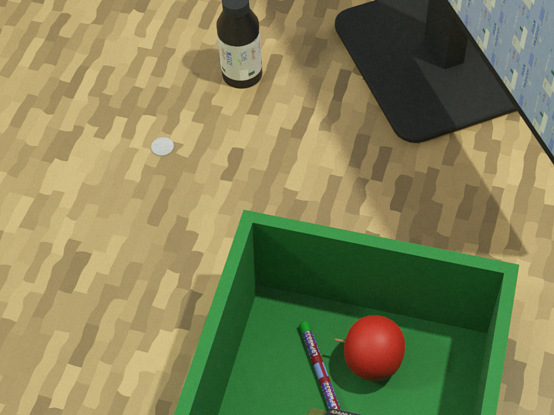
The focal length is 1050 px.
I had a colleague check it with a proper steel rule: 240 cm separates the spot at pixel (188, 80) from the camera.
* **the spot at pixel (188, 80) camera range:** 240 cm
